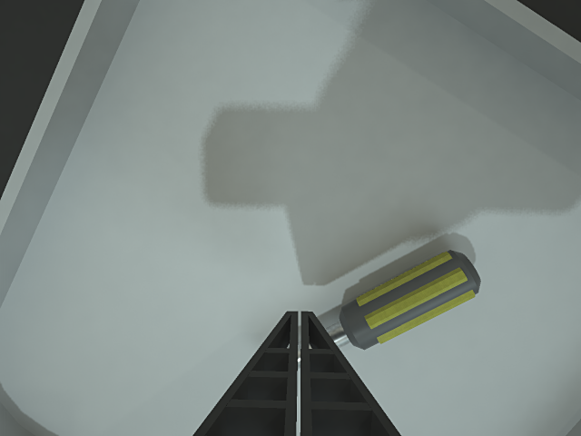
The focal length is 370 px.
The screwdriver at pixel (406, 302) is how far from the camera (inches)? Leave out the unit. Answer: 5.4
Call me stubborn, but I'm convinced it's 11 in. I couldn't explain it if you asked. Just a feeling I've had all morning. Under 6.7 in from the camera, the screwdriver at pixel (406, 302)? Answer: yes
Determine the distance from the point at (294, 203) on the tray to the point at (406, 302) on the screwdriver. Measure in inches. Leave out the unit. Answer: 2.3
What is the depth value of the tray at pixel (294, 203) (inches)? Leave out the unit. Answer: 6
